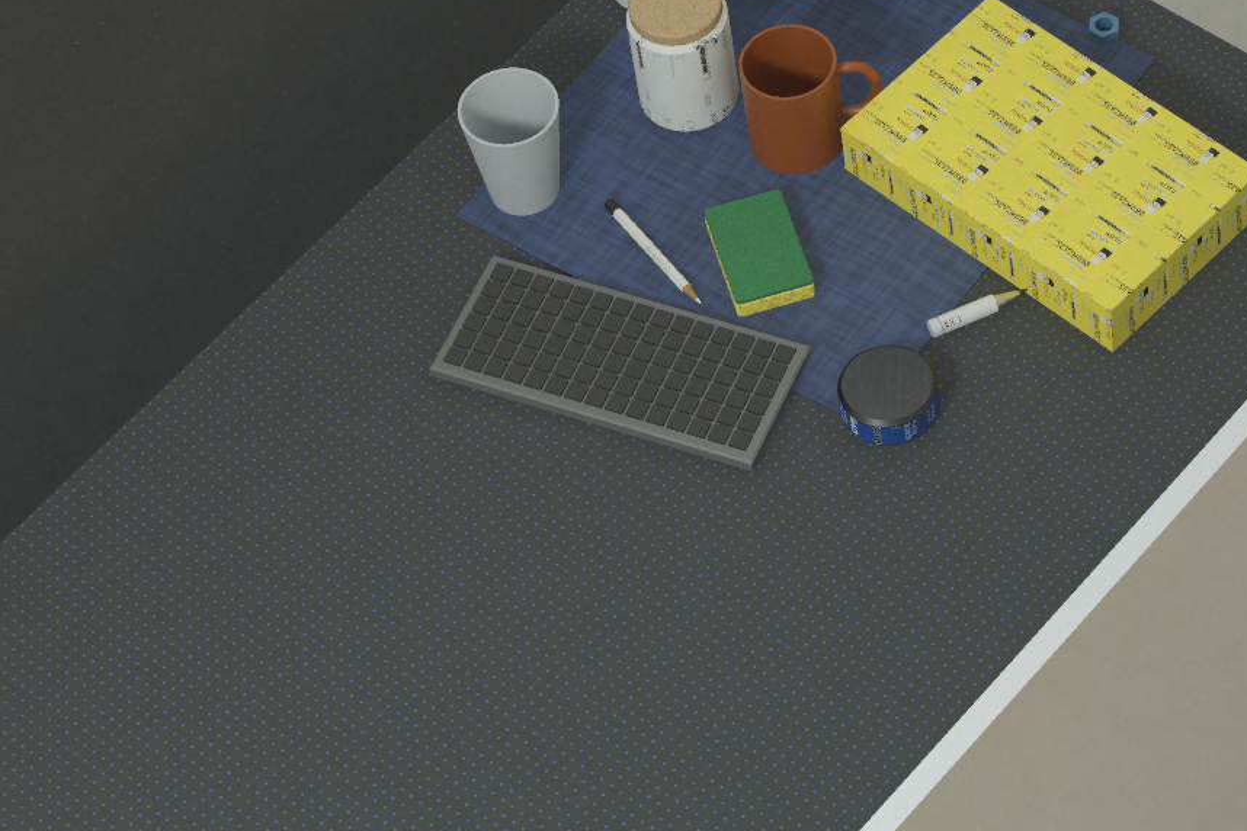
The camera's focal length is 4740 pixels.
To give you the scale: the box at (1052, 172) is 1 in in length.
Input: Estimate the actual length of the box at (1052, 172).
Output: About 1 ft, going by the photo. Is 1 in a typo?
